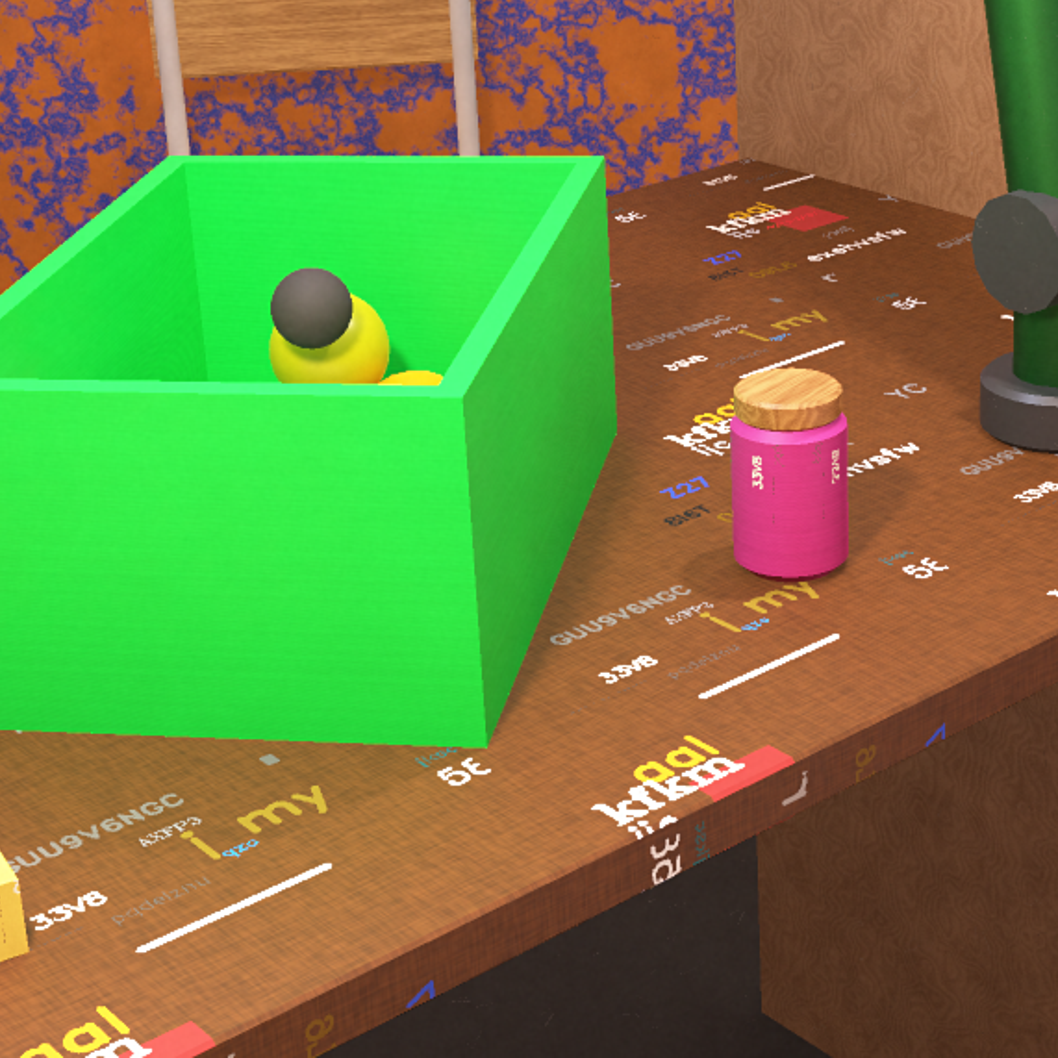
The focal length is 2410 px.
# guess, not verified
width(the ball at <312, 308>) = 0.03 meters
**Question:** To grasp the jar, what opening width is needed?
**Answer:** 0.06 meters, roughly.

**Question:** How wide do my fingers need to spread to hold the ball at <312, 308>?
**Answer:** Just about 0.04 meters.

